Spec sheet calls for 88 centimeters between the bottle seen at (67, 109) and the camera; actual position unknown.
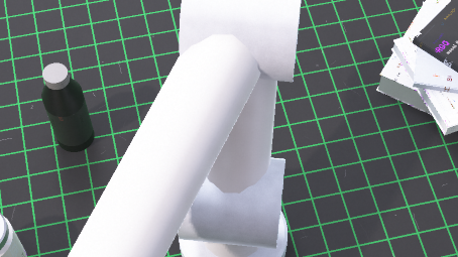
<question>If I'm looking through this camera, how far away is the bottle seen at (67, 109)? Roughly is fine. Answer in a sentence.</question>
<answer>Measured from the camera, the bottle seen at (67, 109) is 101 centimeters away.</answer>
